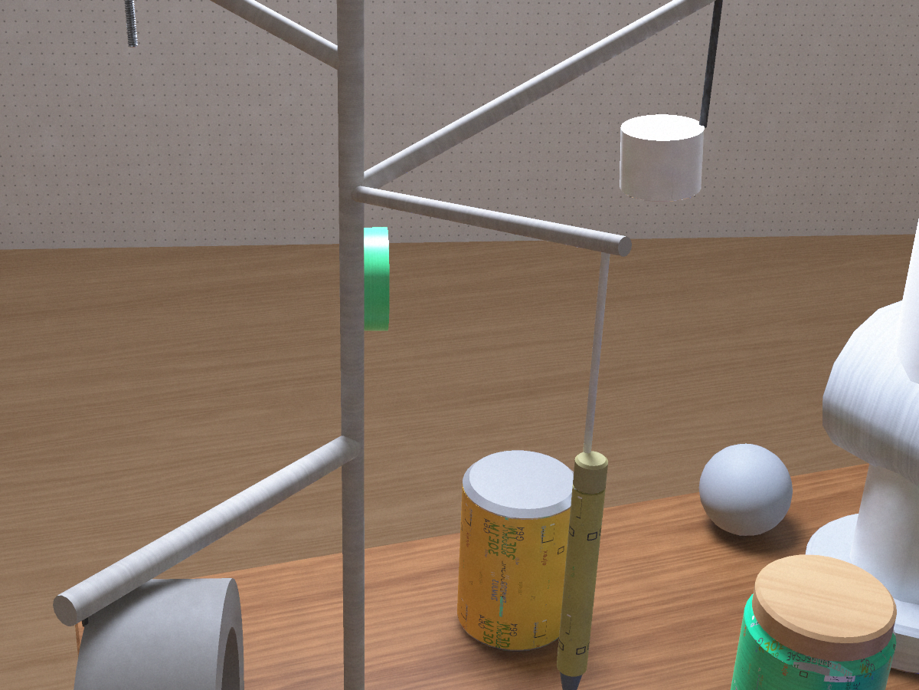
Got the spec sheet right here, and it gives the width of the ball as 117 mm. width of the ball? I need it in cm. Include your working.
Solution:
True size = 11.7 cm (from the question)
No estimate is needed, so the answer is 11.7 cm.
